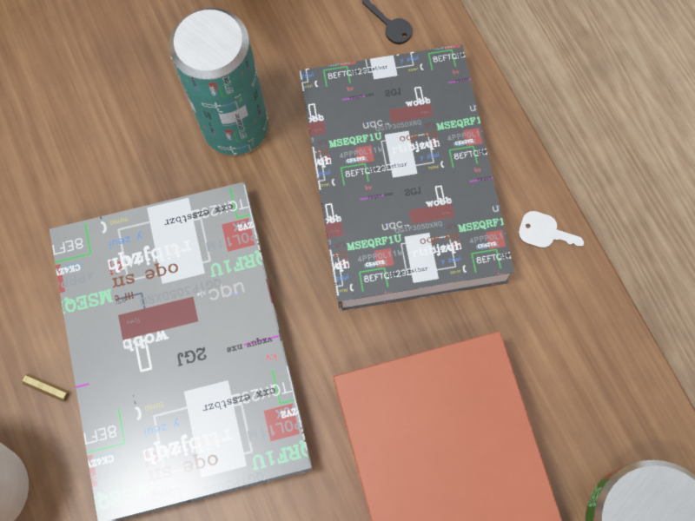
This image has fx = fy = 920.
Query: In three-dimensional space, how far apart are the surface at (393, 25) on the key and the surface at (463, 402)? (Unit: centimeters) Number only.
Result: 31.8
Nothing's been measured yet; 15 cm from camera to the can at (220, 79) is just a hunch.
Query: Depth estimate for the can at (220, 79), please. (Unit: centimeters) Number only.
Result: 60.1
